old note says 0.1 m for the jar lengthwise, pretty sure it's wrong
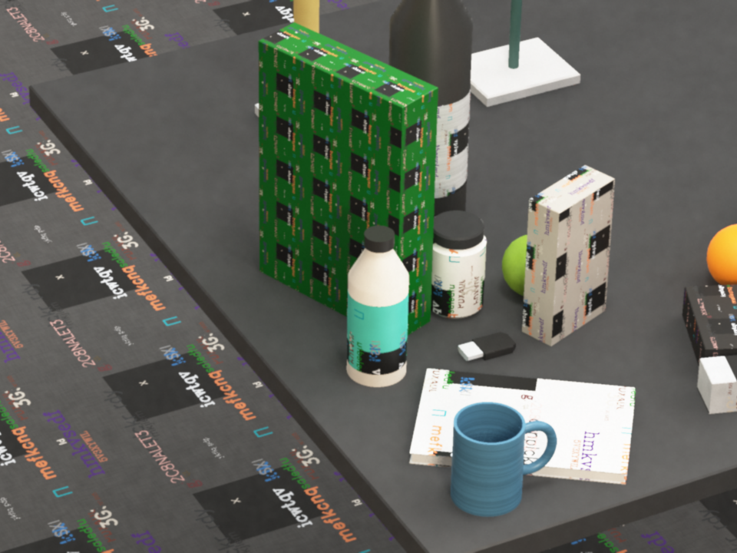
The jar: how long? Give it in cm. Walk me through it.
Depth: about 314.4 cm
Edge pixels: (457, 318), (460, 211)
Size in pixels = sqrt((460 - 457)^2 + (318 - 211)^2) = 107 px
Focal length: about 3040 px
Real size = depth * size in pixels / focal length = 314.4 * 107 / 3040 = 11.1 cm
